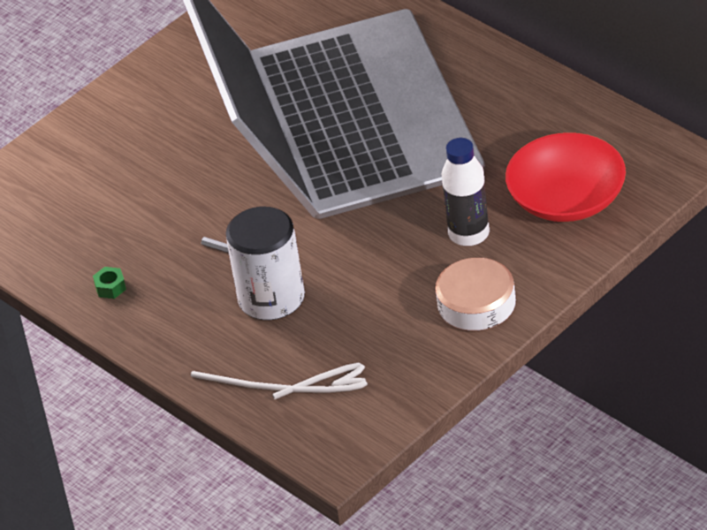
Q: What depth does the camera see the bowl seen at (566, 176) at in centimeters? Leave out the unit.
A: 360
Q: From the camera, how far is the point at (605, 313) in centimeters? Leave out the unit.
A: 406
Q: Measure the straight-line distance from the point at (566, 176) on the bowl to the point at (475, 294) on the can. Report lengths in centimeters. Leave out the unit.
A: 24
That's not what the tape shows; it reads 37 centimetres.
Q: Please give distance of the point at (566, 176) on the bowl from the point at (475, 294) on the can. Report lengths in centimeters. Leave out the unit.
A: 37
